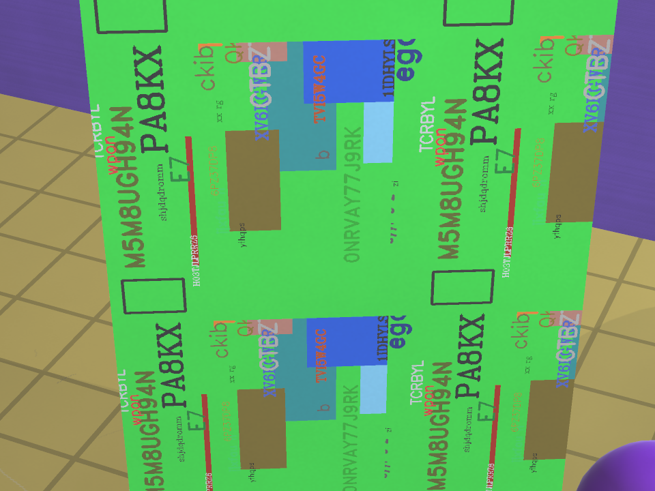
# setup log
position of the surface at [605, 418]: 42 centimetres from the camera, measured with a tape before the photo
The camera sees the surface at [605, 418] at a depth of 42 centimetres.
